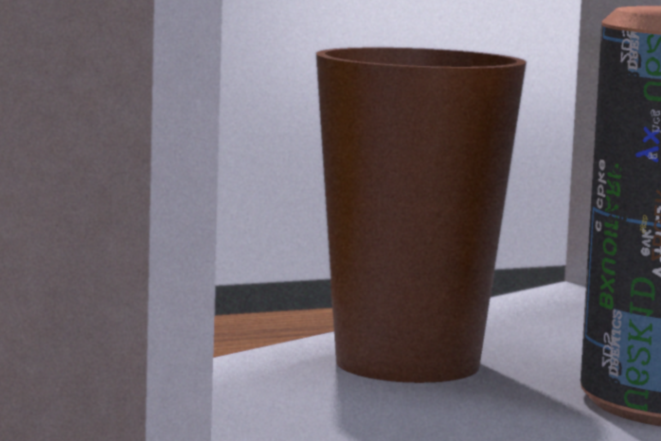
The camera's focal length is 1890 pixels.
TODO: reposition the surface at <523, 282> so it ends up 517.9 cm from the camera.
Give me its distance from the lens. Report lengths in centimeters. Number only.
512.9
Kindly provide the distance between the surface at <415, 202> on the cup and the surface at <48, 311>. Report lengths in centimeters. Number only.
29.1
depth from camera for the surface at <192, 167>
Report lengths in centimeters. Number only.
29
